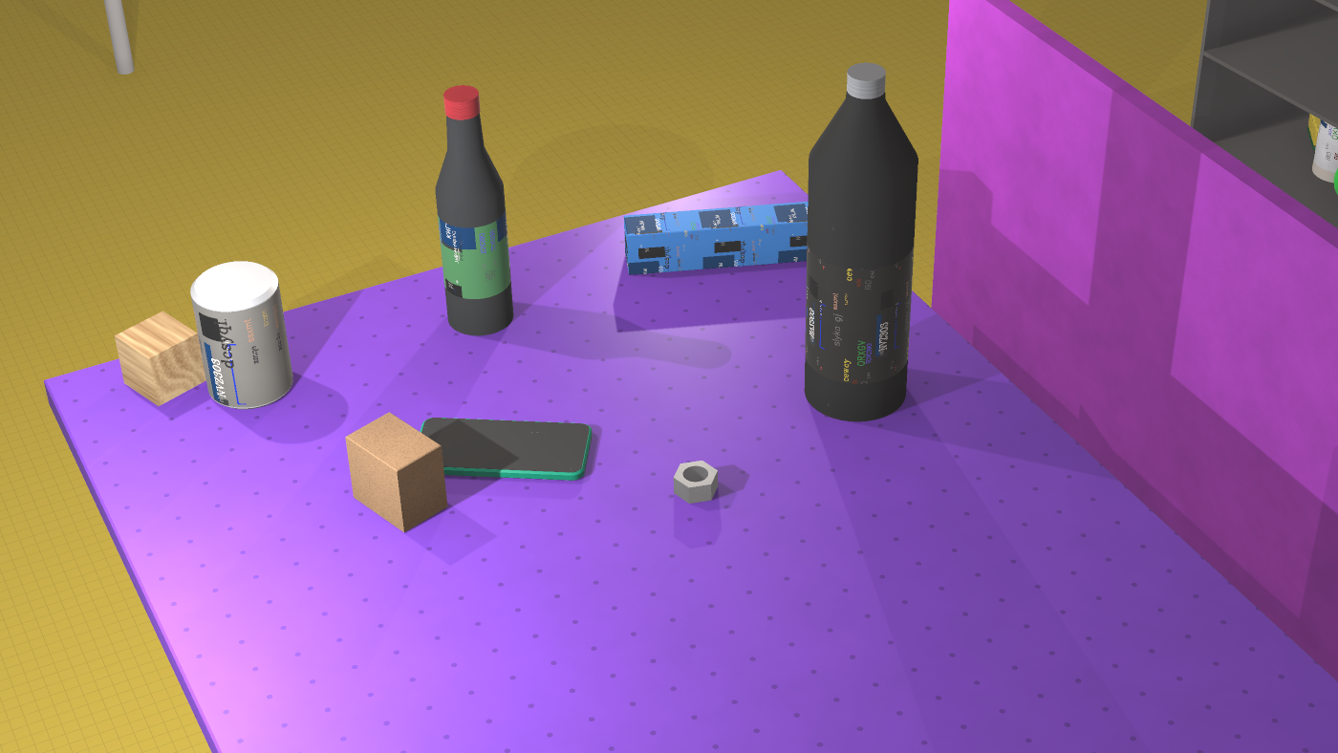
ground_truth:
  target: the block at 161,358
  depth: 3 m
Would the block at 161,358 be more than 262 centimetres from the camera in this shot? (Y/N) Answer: Y
